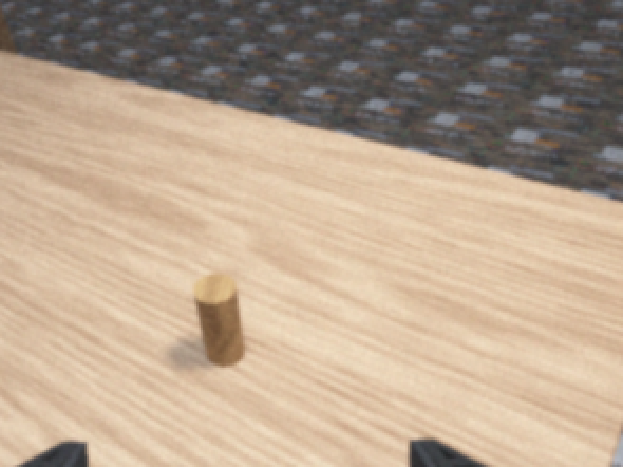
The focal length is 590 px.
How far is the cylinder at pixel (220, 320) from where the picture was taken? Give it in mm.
Around 368 mm.
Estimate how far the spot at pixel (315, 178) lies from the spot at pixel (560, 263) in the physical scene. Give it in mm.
Around 225 mm.
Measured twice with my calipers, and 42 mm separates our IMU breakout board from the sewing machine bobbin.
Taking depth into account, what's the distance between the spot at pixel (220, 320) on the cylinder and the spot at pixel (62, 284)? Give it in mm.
Around 180 mm.
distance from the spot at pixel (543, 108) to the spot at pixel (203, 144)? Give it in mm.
Around 2047 mm.
